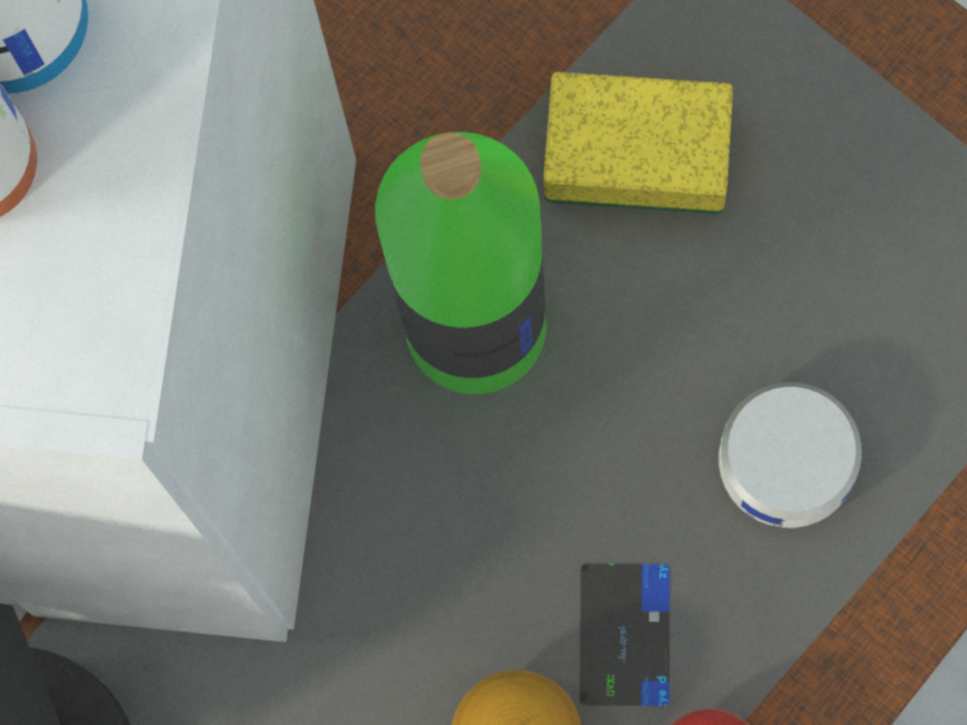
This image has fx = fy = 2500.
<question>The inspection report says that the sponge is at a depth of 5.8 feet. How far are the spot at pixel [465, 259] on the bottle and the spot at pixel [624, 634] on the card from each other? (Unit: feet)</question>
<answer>1.2 feet</answer>
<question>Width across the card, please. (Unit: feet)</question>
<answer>0.2 feet</answer>
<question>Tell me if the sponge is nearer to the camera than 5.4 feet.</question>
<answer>no</answer>
